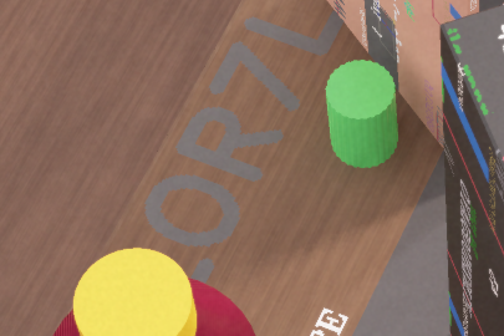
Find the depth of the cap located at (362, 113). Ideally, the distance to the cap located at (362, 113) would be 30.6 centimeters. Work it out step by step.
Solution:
True size ~ 2.1 cm
Edges: (328, 115), (395, 111)
Apparent size = sqrt((395 - 328)**2 + (115 - 111)**2) = 67 px
Focal length ~ 2630 px
Distance from the camera = focal length * true size / apparent size = 2630 * 2.1 / 67 = 82.4 cm
